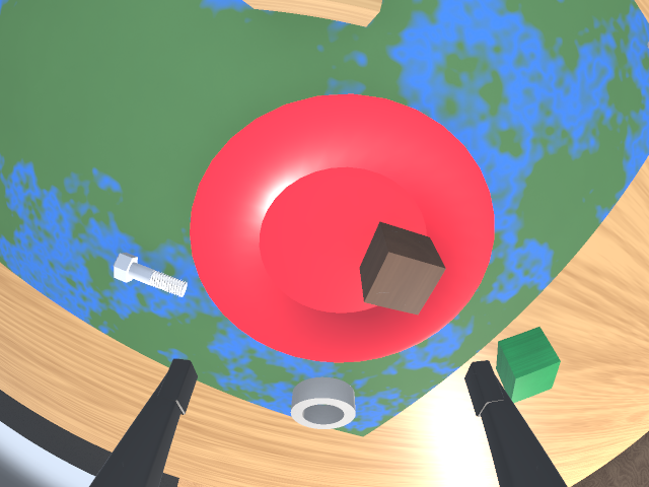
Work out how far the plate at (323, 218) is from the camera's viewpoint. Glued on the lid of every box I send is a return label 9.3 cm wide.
16.2 cm.
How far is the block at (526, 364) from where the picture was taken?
18.7 cm.
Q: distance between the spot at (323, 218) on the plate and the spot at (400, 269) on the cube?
4.6 cm.
